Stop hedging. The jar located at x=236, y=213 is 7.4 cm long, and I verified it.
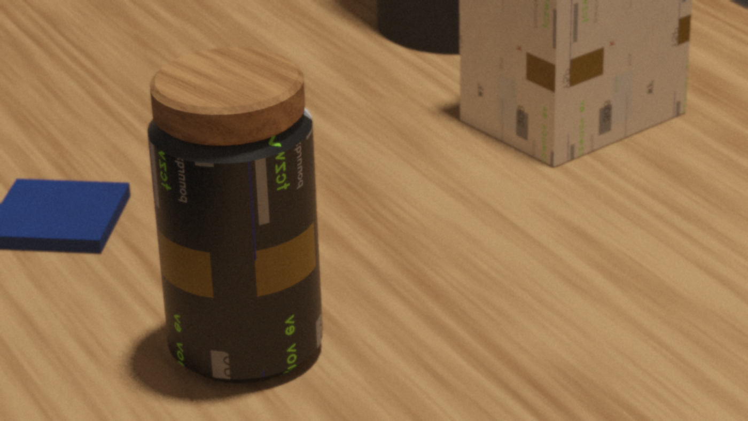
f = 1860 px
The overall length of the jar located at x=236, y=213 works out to 7.4 cm.
